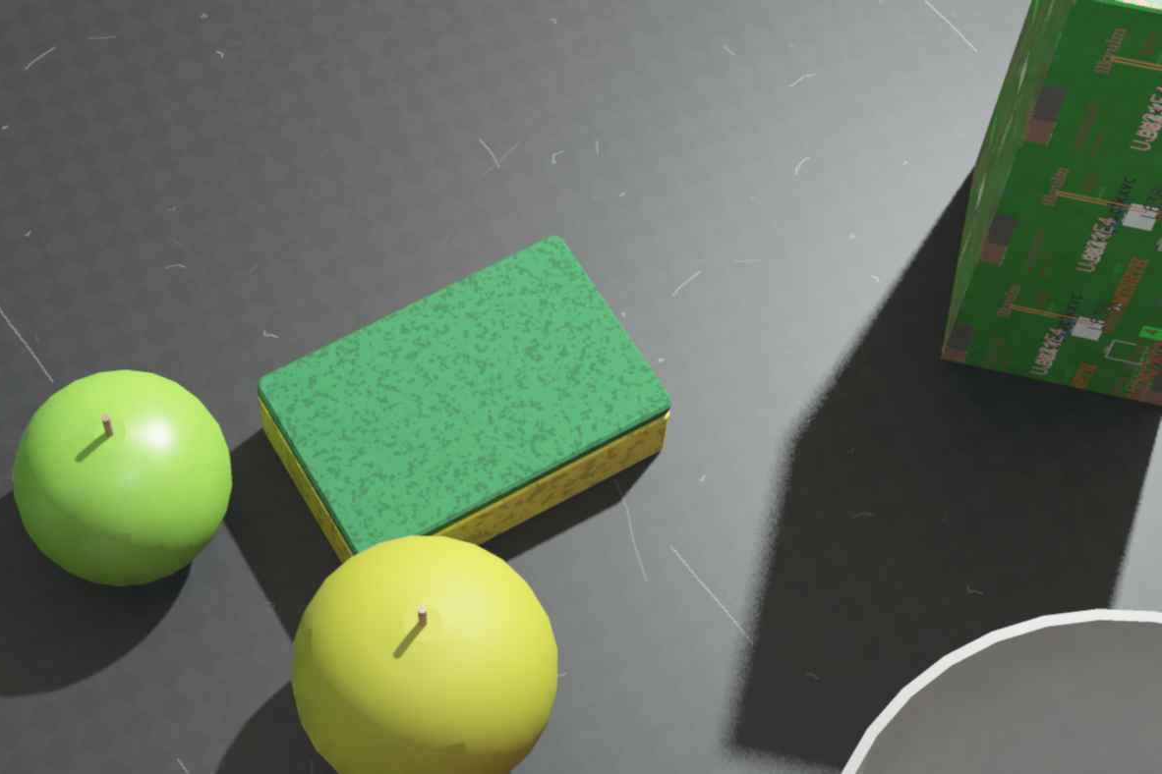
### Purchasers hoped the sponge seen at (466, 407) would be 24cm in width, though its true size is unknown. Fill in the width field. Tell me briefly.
Close to 7.6cm.

